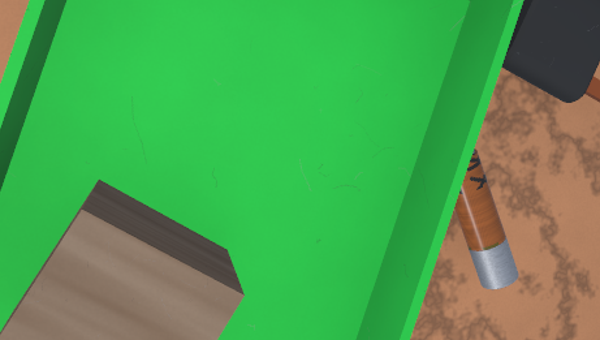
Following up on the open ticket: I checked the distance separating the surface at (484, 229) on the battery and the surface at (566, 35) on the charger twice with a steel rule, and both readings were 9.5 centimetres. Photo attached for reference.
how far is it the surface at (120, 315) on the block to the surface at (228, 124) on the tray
About 9.1 centimetres.
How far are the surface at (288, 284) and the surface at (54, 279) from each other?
About 10.6 centimetres.
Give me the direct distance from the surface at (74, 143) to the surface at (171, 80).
About 4.4 centimetres.
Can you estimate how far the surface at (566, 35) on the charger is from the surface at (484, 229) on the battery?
9.5 centimetres.
